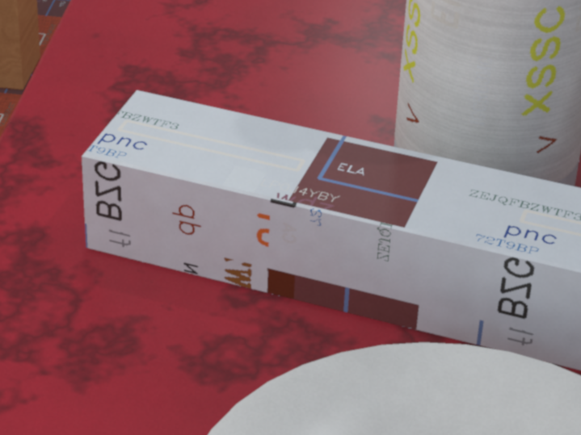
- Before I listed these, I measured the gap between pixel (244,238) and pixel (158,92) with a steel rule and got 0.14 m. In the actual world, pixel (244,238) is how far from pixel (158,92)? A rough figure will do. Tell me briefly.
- Straight line: 0.14 m.
